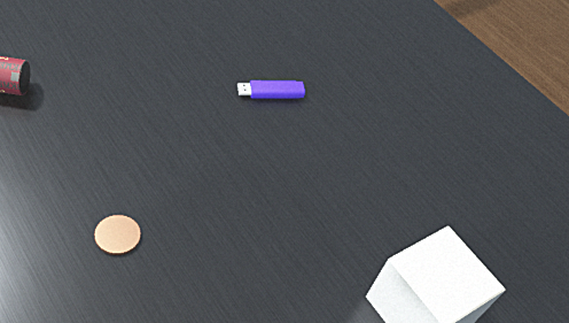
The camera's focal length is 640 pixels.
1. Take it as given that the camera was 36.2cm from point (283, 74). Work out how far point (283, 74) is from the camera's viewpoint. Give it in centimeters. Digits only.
36.2
